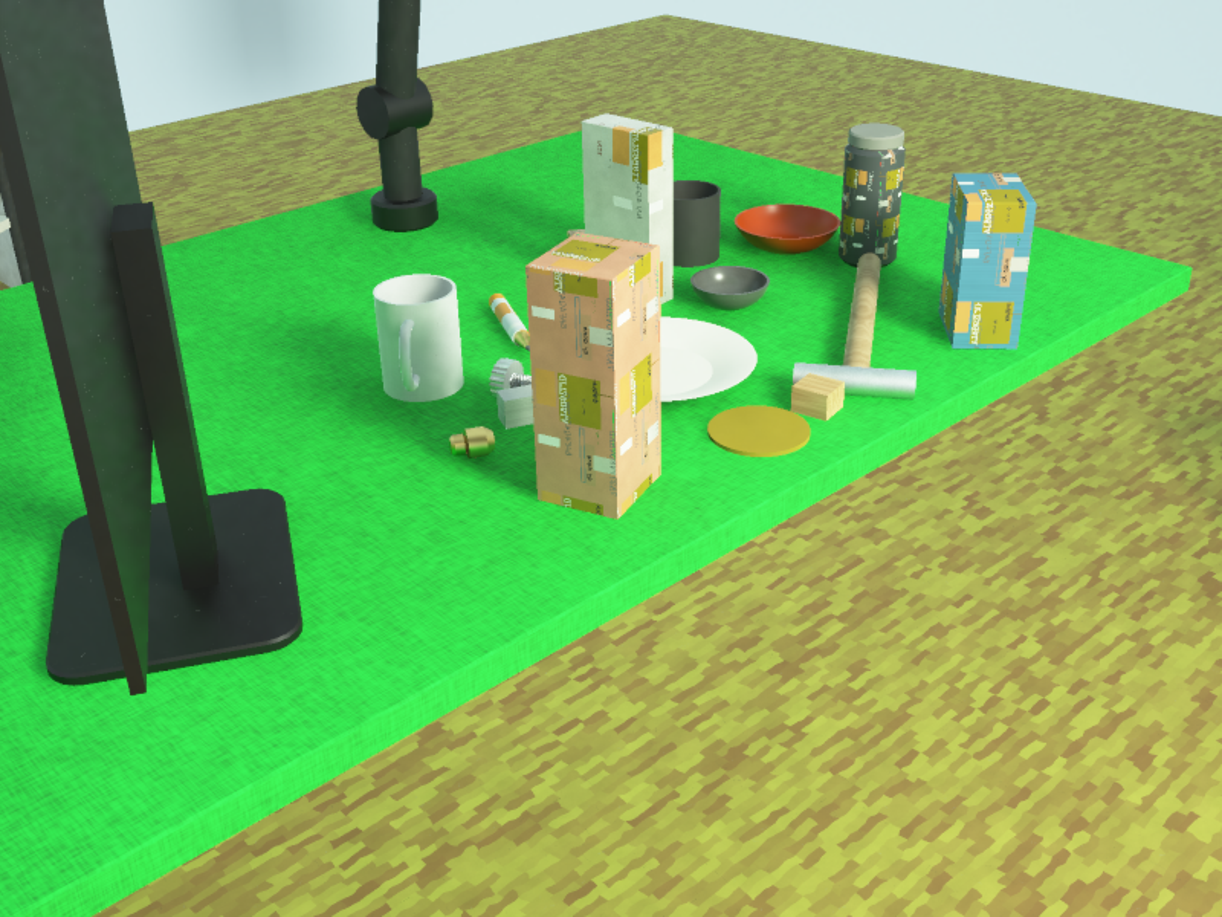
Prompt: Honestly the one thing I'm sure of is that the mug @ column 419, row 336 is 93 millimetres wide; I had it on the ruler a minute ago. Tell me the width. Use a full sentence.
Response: The mug @ column 419, row 336 has a width of 93 millimetres.

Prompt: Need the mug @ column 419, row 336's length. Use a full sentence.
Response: The true length of the mug @ column 419, row 336, not its pixel size, is 157 millimetres.

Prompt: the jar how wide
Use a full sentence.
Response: The span of the jar from edge to edge is 81 millimetres.

